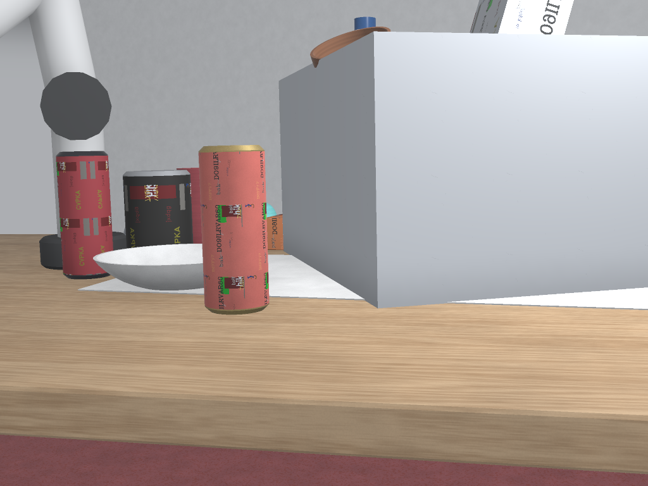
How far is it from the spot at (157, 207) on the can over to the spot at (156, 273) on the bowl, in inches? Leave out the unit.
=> 6.4
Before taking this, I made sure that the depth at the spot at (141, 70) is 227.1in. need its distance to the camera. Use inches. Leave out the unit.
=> 227.1
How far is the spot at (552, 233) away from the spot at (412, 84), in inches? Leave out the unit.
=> 7
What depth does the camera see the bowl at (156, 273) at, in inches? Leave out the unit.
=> 27
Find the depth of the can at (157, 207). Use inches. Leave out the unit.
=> 32.7
